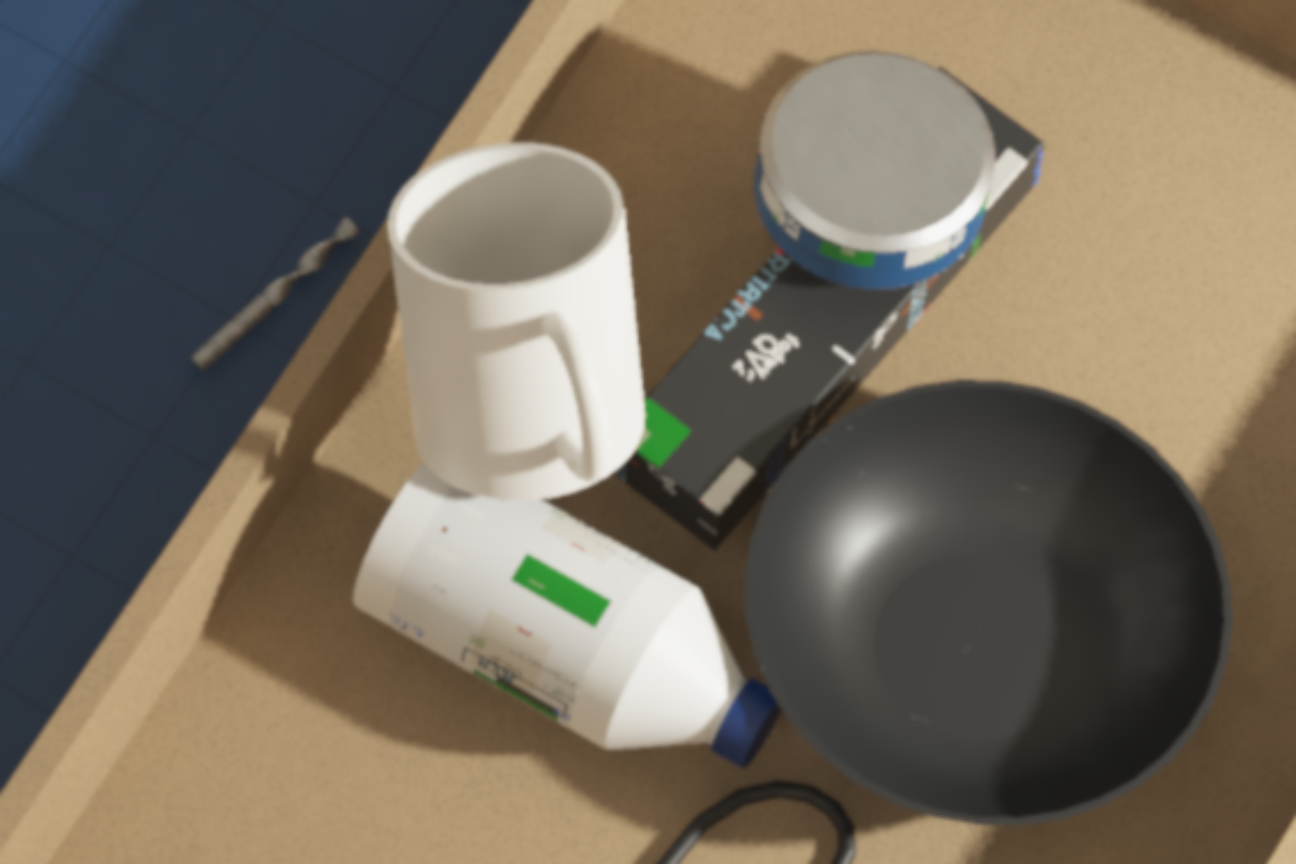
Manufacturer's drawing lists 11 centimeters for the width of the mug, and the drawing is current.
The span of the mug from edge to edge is 11 centimeters.
